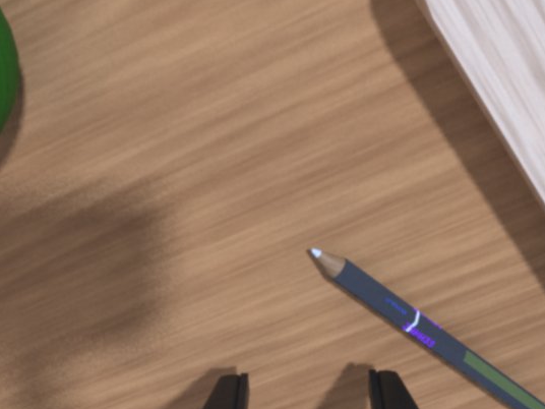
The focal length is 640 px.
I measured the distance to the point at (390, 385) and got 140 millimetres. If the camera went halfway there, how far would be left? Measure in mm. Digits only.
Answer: 70
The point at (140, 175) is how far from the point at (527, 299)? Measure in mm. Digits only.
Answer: 93
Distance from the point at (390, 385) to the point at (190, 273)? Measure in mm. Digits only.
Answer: 51
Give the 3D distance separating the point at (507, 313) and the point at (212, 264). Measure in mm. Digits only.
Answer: 71
